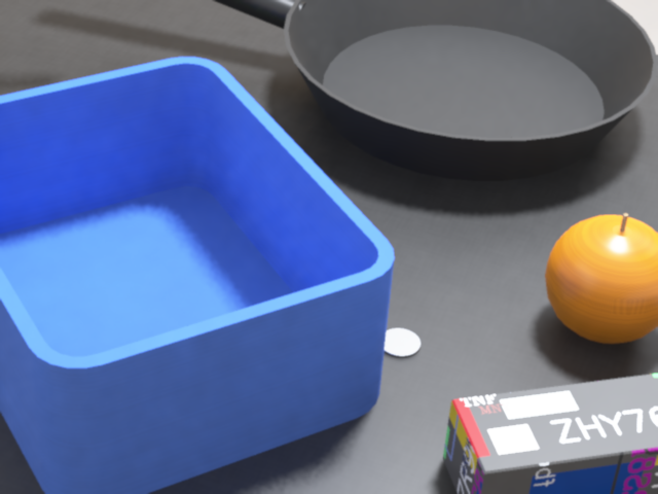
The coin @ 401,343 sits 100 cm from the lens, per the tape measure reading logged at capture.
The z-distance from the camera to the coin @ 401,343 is 100 cm.
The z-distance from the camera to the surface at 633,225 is 98.9 cm.
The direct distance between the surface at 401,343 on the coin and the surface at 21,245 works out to 29.6 cm.
